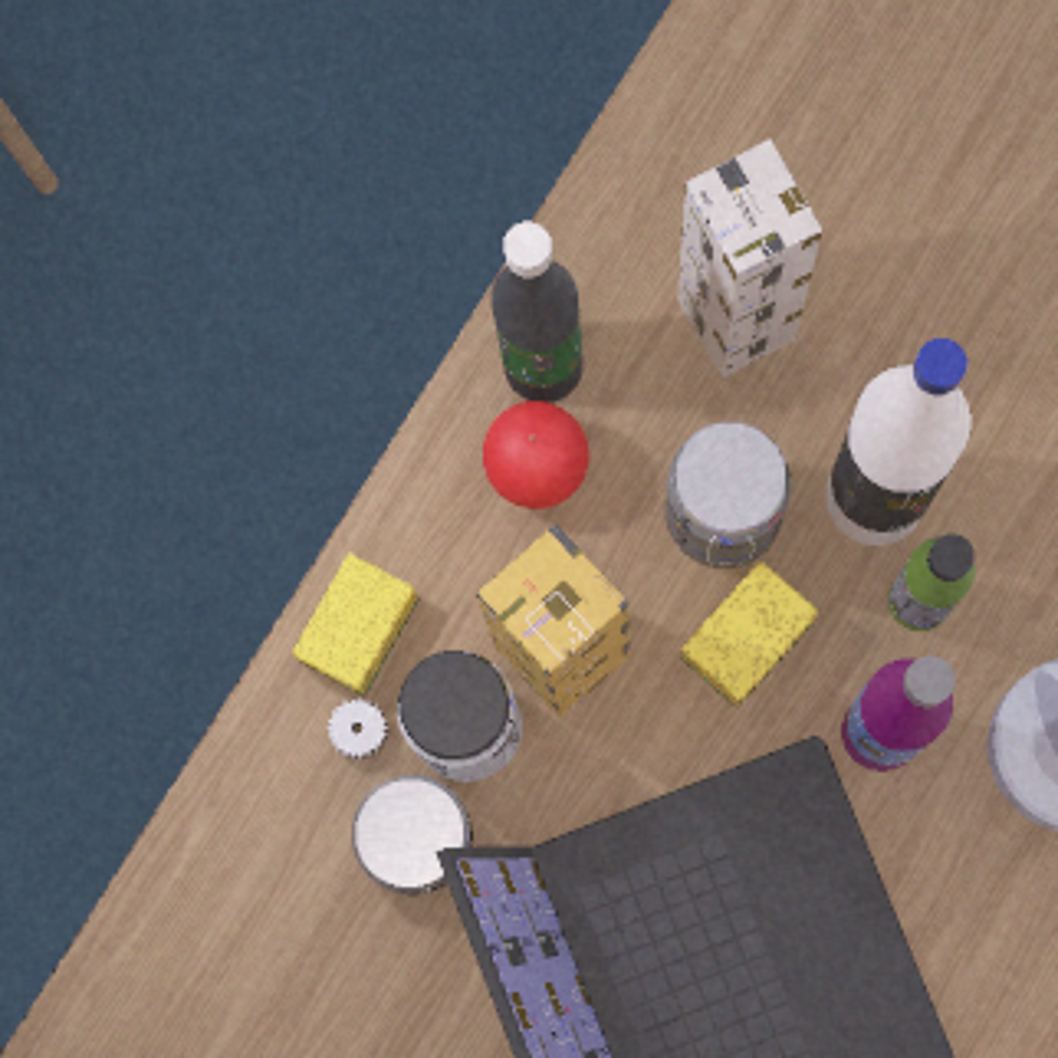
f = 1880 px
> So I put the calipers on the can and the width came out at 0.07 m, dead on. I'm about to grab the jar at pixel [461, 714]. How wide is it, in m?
0.08
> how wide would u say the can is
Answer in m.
0.07
